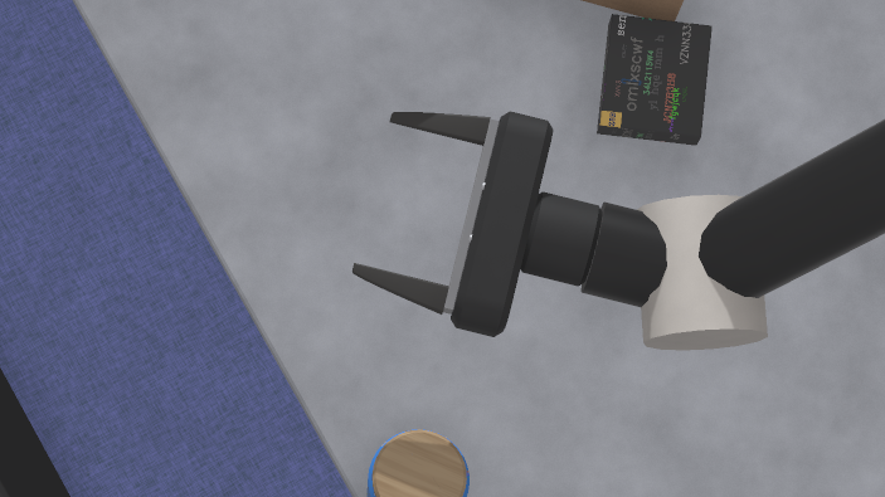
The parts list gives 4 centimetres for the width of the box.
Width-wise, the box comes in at 4 centimetres.
